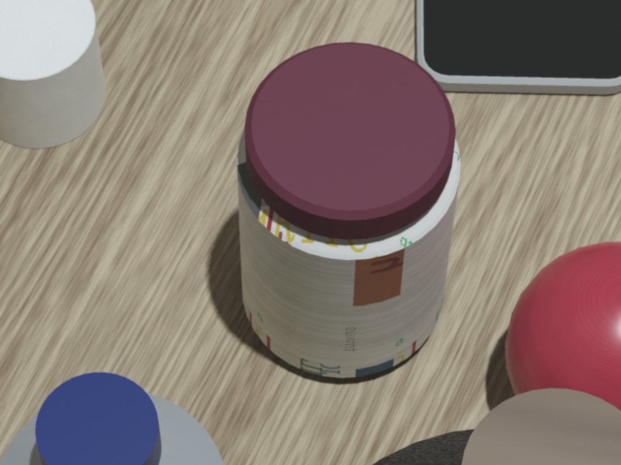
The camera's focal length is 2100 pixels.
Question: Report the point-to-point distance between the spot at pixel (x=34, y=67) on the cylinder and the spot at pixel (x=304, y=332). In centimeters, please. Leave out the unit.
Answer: 12.6

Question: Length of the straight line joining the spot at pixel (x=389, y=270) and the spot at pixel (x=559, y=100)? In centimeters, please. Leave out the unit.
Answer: 14.4

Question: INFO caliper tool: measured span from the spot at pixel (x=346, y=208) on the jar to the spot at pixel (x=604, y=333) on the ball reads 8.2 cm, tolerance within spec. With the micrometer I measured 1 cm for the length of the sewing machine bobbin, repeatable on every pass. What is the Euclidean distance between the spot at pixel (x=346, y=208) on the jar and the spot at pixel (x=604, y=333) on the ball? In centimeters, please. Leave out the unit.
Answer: 8.2

